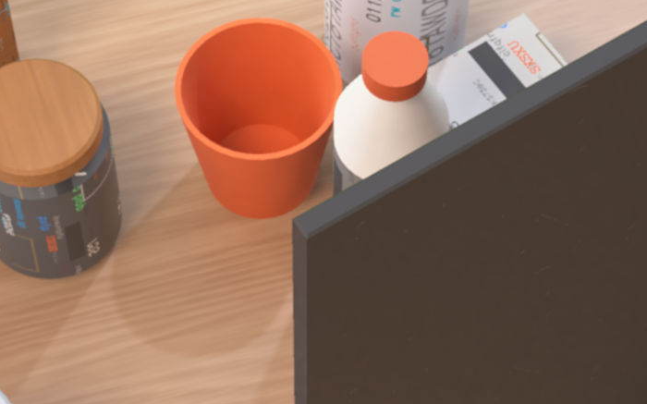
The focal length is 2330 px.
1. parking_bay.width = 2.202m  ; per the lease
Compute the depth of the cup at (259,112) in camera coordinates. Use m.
~1.219m
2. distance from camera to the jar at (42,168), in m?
~1.092m
